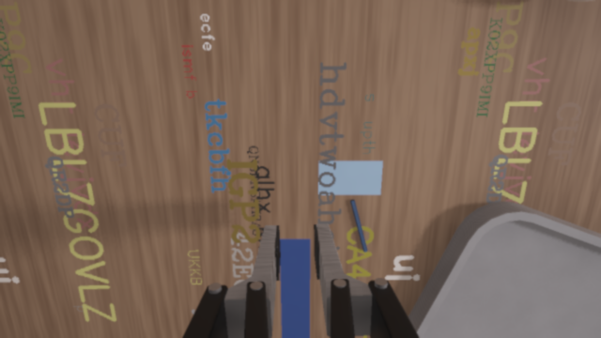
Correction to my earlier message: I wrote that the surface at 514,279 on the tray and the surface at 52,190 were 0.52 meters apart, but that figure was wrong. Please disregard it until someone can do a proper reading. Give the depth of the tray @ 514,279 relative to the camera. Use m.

About 0.235 meters from the camera.

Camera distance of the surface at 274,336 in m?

Around 0.251 meters.

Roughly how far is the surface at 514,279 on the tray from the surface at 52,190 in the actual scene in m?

Approximately 0.305 meters.

